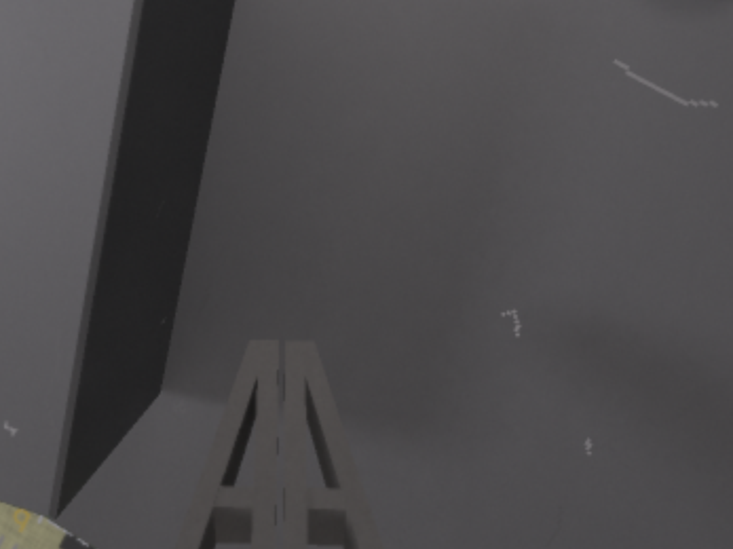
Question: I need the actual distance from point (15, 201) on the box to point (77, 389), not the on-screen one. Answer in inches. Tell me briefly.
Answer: approx 1 inch

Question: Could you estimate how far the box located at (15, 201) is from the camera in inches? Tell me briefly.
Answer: 4.2 inches from the camera.

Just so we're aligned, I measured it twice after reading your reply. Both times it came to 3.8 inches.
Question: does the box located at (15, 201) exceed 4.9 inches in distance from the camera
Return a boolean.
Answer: false

